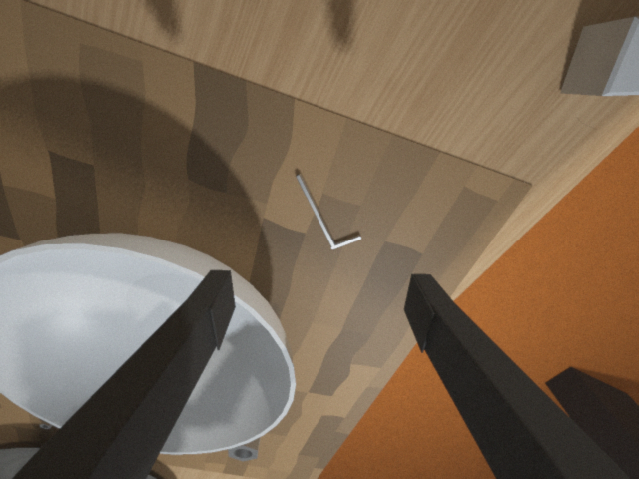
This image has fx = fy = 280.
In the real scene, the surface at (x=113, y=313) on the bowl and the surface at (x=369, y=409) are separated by 184.8cm, point to point.
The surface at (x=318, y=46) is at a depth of 14cm.
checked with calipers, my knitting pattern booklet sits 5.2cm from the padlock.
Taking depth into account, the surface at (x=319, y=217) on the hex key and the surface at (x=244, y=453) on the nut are 30.5cm apart.
